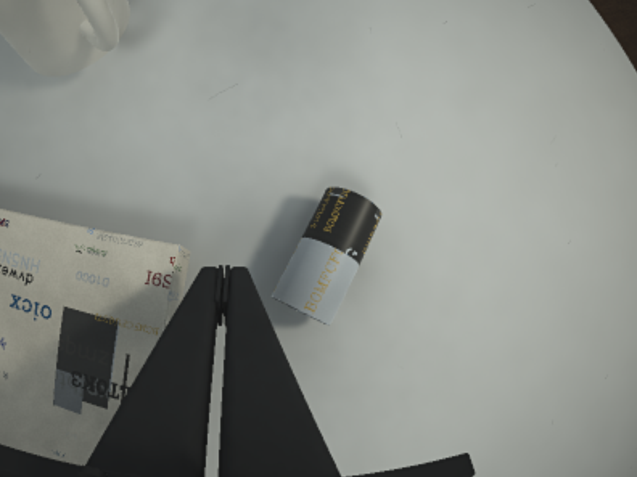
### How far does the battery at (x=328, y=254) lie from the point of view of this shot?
135 millimeters or so.

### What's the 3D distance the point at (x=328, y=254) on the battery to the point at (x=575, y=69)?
roughly 249 millimeters

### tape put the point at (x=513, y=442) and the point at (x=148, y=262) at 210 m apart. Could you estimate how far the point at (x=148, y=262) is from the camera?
Estimated at 125 millimeters.

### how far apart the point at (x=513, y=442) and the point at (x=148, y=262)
Roughly 207 millimeters. The 210 m figure must have the wrong number or unit.

